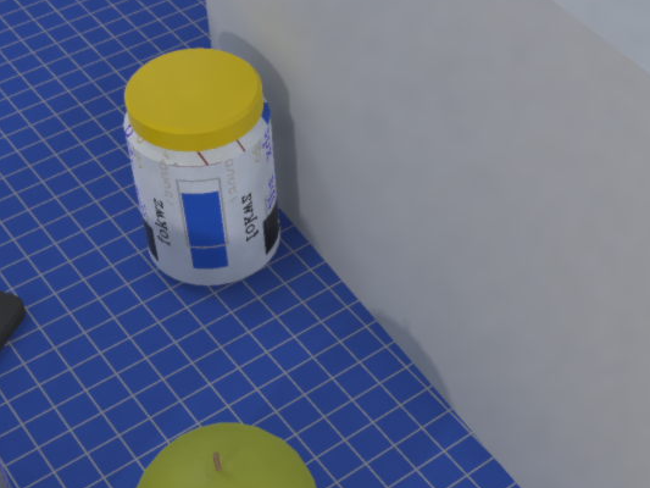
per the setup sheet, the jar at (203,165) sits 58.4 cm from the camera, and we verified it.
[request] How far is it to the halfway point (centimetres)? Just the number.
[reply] 29.2
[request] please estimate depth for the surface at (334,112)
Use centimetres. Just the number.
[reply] 57
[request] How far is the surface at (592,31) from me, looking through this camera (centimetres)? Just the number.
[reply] 36.8
